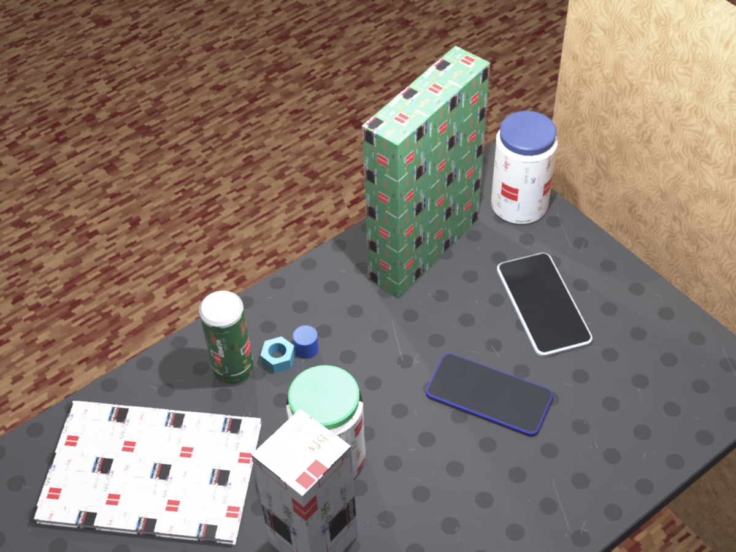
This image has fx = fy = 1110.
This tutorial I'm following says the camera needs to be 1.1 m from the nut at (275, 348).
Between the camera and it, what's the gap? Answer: About 1.45 m
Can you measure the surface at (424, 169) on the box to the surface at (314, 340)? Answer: About 0.26 m
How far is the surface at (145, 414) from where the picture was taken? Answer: About 1.39 m
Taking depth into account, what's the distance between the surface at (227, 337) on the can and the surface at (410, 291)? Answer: About 0.29 m
